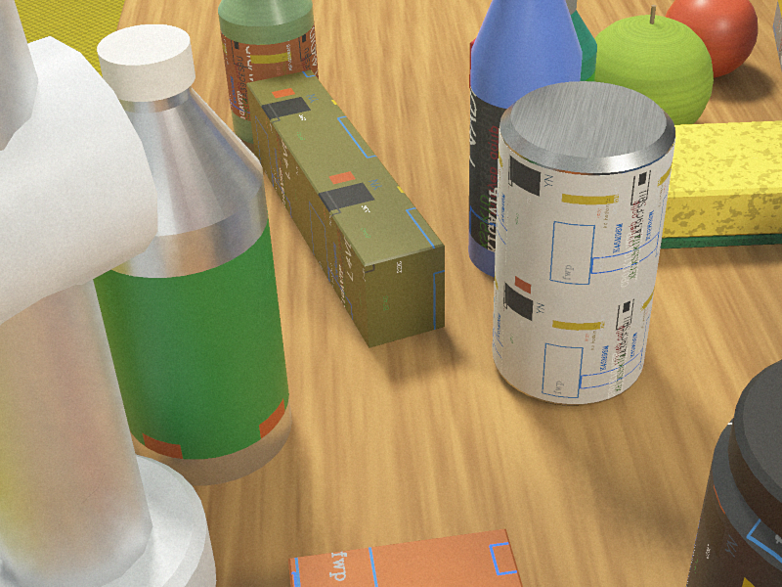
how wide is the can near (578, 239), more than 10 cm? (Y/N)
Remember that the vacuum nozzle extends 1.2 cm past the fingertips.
N
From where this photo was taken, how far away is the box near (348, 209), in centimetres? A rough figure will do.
52
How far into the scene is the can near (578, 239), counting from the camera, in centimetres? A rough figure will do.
42
